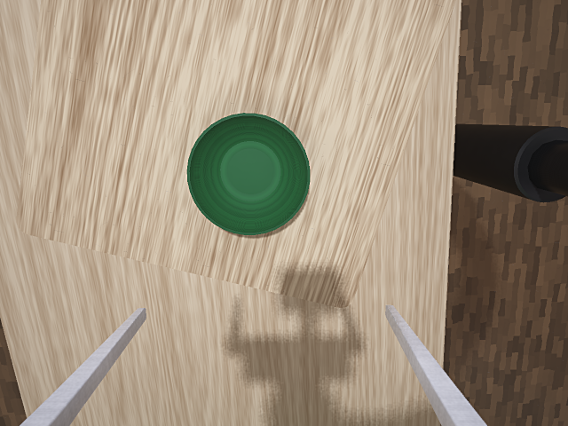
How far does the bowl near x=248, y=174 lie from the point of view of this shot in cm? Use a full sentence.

Along the camera's viewing axis, the bowl near x=248, y=174 is 45.3 cm out.

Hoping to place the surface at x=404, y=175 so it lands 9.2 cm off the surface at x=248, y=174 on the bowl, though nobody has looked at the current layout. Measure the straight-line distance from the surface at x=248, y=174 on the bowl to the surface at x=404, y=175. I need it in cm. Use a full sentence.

The 3D distance between the surface at x=248, y=174 on the bowl and the surface at x=404, y=175 comes to 18.9 cm.

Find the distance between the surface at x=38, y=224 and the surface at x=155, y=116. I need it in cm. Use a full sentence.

The surface at x=38, y=224 and the surface at x=155, y=116 are 19.7 cm apart.

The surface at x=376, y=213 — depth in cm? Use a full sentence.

In camera coordinates, the surface at x=376, y=213 has a depth of 47.4 cm.

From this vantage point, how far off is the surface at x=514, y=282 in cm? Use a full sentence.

The camera sees the surface at x=514, y=282 at a depth of 117.7 cm.

